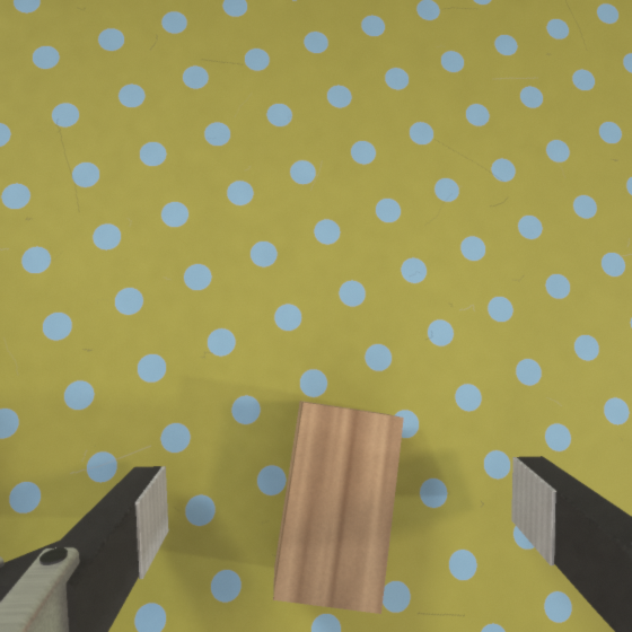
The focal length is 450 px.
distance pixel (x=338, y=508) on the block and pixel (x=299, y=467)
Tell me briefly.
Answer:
roughly 15 millimetres
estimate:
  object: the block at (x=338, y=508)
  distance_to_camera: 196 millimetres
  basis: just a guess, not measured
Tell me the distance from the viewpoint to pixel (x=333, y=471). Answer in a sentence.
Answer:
Pixel (x=333, y=471) sits about 125 millimetres away.
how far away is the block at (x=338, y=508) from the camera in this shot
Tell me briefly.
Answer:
Looks like 123 millimetres.
